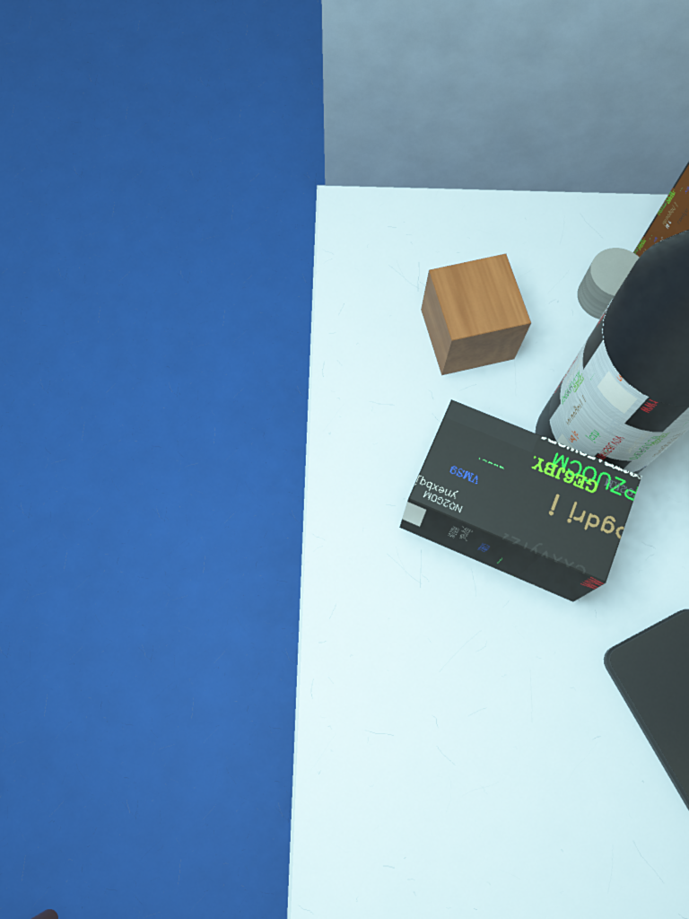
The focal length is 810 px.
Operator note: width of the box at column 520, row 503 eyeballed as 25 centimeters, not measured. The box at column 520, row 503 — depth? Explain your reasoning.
Real size ≈ 12.0 cm
Edge pixels: (423, 464), (618, 543)
Size in pixels = √((618 - 423)² + (543 - 464)²) = 210 px
Depth = focal length · real size / size in pixels = 810 · 12.0 / 210 = 46.3 cm
